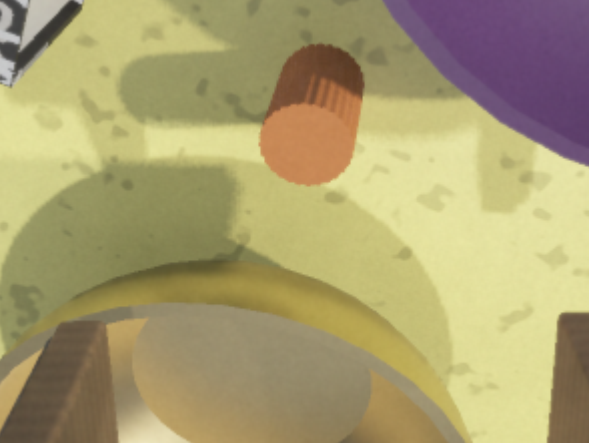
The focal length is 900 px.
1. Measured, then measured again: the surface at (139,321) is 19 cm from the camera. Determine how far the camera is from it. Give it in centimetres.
19
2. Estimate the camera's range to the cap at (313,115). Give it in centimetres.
13.6
